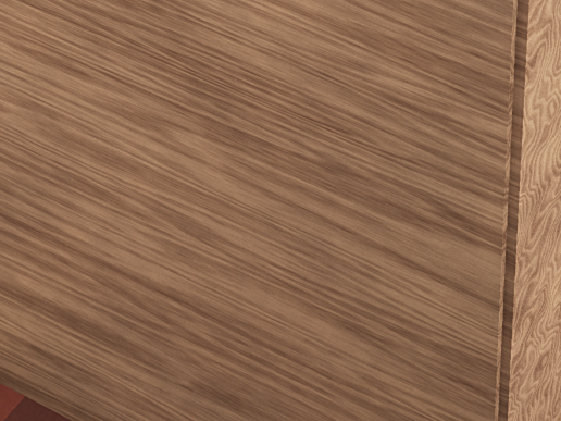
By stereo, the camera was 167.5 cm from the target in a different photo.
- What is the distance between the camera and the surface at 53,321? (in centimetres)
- about 123.6 cm
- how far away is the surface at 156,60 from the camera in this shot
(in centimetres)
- about 102.3 cm
